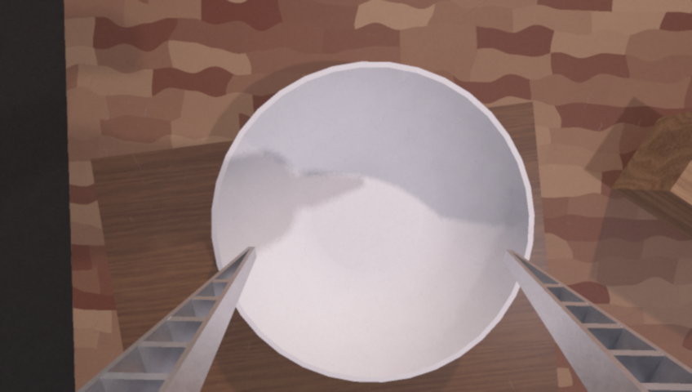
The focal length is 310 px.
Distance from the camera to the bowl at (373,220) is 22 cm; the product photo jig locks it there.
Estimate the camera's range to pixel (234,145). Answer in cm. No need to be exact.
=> 18
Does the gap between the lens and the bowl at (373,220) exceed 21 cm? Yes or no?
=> Yes.
